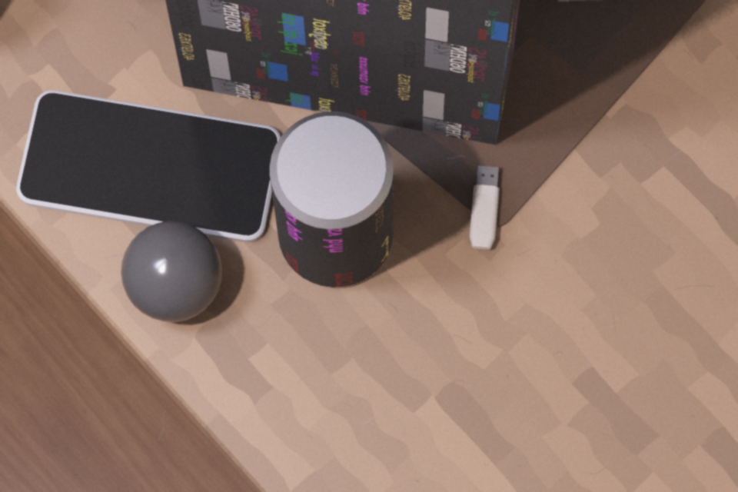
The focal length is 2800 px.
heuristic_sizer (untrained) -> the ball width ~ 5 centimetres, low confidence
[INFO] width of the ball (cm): 6
